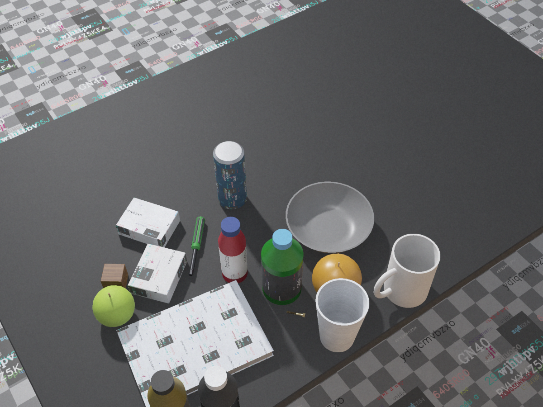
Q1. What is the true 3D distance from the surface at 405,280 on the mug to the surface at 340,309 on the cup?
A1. 11.1 centimeters

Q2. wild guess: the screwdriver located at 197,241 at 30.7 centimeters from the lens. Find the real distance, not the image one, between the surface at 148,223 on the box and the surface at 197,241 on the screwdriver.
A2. 9.3 centimeters

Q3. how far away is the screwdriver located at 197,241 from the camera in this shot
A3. 118.7 centimeters

